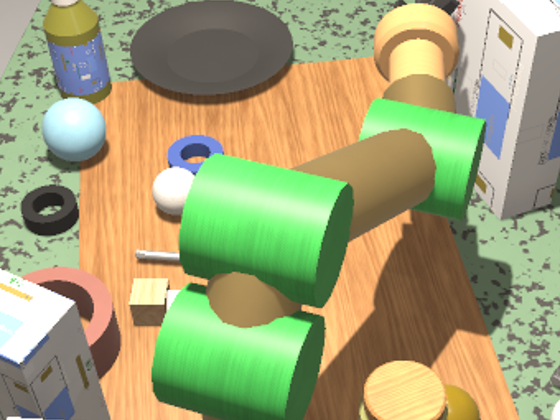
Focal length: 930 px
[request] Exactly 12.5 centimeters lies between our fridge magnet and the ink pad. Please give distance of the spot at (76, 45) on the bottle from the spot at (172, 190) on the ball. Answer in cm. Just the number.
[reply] 22.4
